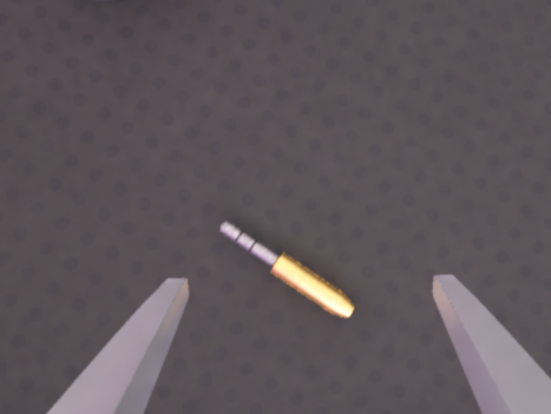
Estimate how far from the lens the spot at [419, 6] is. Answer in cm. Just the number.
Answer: 25.9
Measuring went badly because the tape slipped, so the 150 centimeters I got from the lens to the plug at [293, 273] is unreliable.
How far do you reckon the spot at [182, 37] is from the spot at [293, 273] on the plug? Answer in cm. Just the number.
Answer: 12.6
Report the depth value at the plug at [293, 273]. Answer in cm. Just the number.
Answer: 23.1
